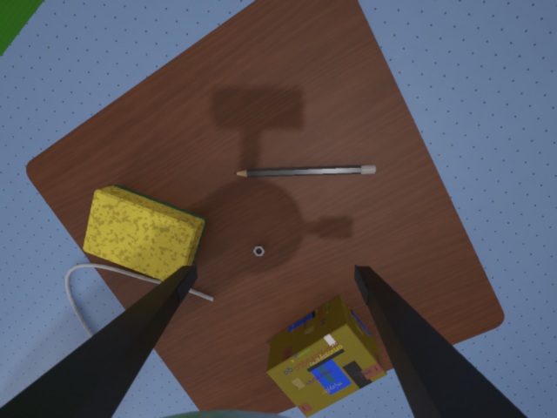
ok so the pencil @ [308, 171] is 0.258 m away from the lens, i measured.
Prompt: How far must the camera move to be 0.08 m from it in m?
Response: 0.178 m.

